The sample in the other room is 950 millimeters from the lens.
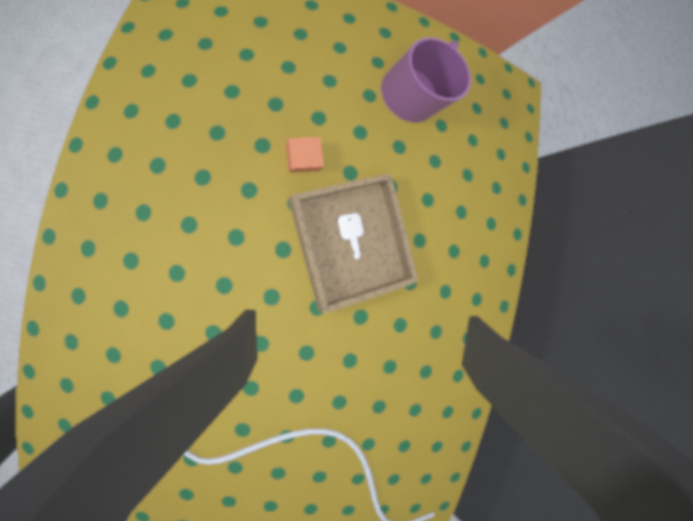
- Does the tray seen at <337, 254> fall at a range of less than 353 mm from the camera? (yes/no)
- no
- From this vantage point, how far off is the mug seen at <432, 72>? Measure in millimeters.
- 447 mm
